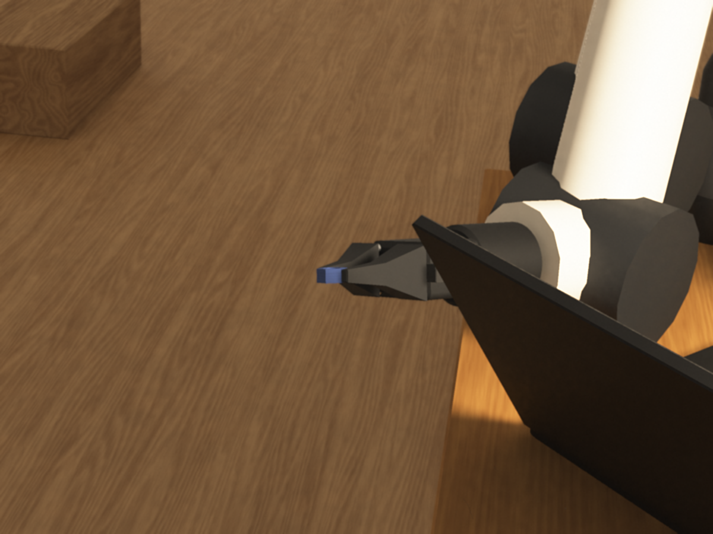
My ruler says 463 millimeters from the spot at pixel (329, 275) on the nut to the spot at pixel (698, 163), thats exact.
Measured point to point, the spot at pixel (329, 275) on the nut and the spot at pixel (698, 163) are 463 millimeters apart.
